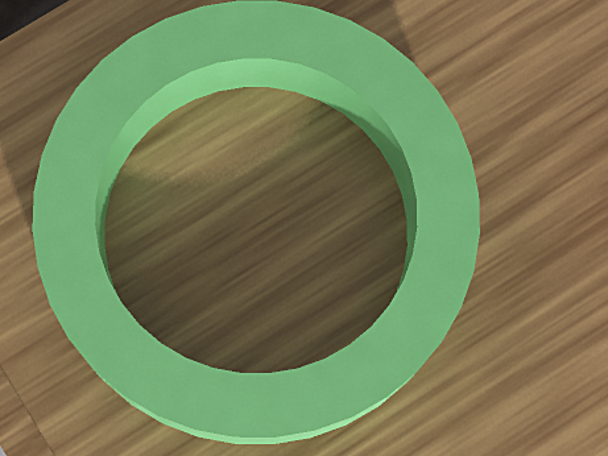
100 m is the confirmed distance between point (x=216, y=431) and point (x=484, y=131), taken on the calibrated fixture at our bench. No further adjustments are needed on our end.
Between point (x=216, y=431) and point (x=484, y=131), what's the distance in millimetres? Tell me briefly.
I think there's been a mix-up: it looks like 105 millimeters, not 100 m.
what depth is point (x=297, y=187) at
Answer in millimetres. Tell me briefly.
398 millimeters.
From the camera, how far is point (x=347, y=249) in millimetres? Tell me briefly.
Point (x=347, y=249) sits about 395 millimeters away.
